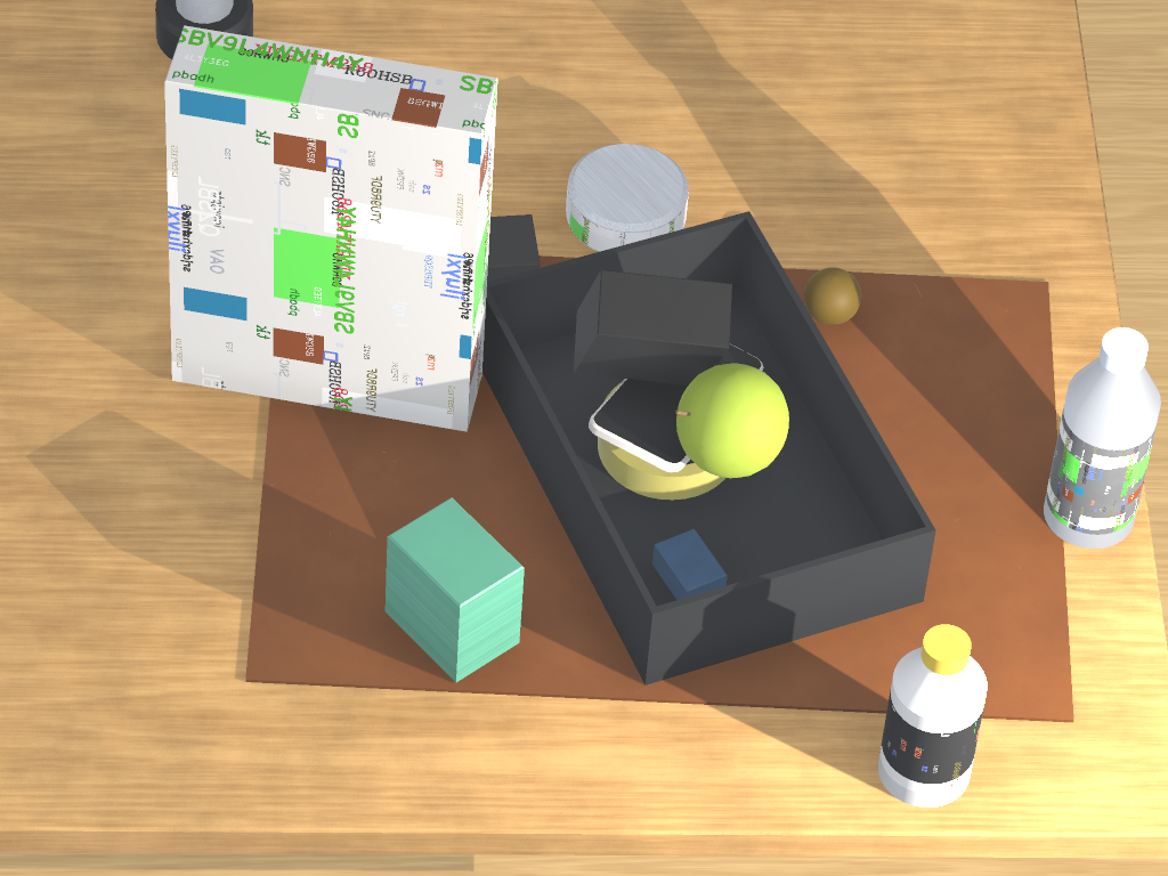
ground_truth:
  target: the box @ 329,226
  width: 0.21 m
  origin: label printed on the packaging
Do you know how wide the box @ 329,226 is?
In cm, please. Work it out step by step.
Physical span = 21.0 cm (your figure)
There's nothing to calculate: the width is 21.0 cm.
